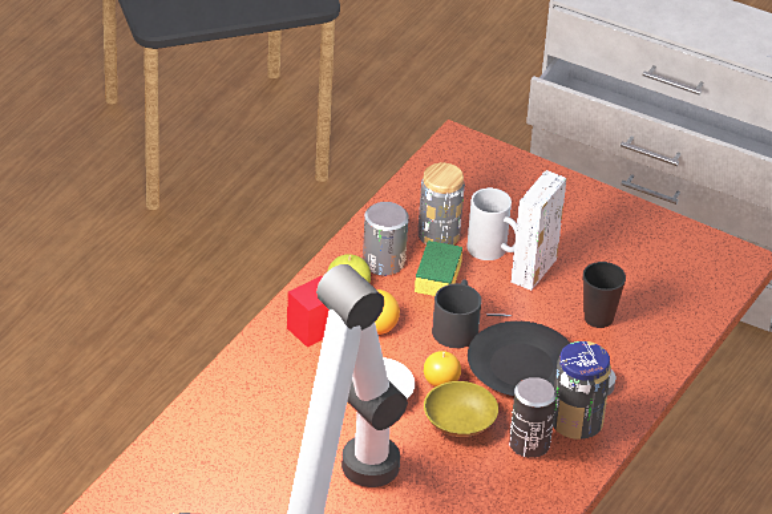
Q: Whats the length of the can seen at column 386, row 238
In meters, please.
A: 0.13 m
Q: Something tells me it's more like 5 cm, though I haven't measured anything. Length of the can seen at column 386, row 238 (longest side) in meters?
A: 0.13 m
